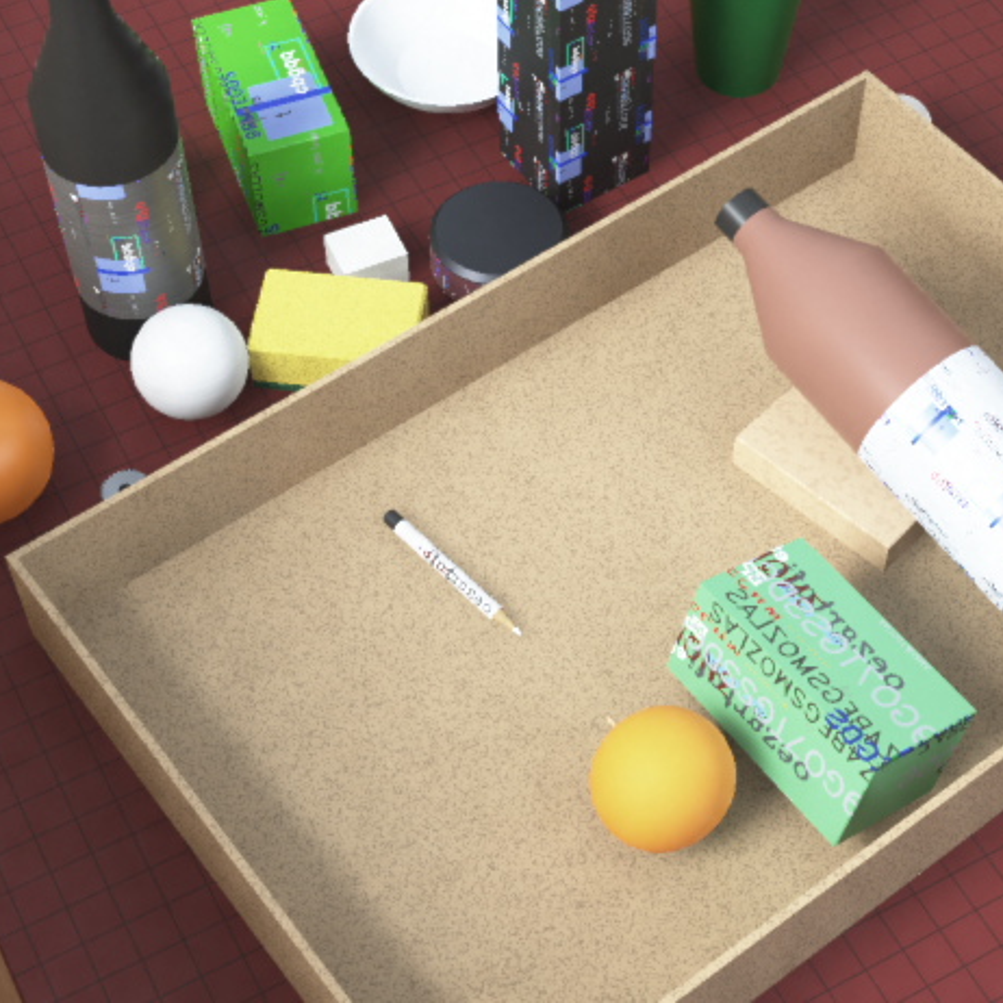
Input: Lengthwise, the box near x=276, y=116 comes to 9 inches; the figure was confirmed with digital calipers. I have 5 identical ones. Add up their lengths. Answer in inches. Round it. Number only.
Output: 45
